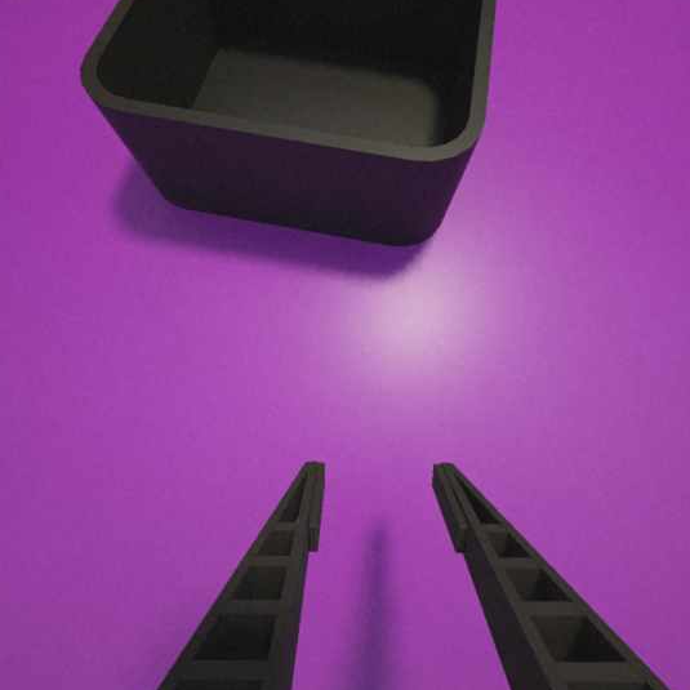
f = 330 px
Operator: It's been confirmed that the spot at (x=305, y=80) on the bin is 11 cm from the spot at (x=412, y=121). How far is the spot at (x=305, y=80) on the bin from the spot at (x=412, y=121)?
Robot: I get 11 cm.
